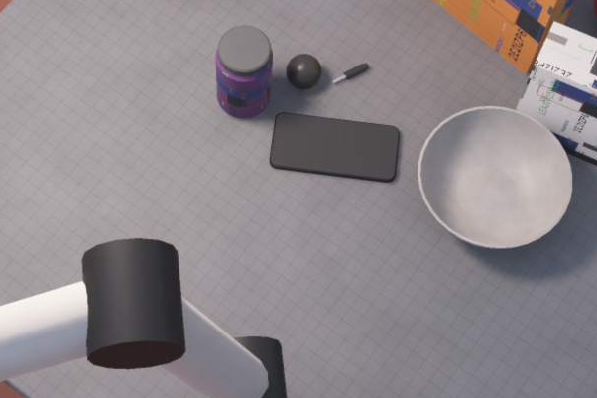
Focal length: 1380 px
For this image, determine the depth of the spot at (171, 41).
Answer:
166.9 cm from the camera.
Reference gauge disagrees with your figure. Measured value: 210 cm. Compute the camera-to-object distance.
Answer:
The depth is 210 cm.
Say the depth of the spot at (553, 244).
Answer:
The depth is 199.9 cm.
